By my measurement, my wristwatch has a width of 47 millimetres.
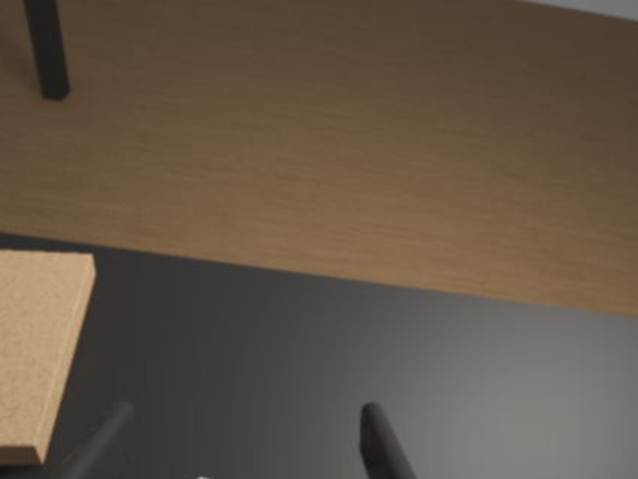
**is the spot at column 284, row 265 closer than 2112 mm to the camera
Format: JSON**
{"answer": true}

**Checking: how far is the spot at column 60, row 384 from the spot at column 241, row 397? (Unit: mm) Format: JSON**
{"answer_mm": 112}

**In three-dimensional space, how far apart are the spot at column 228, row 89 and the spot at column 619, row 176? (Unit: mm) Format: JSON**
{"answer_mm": 1663}

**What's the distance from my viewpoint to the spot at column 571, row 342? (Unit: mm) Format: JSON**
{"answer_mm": 425}

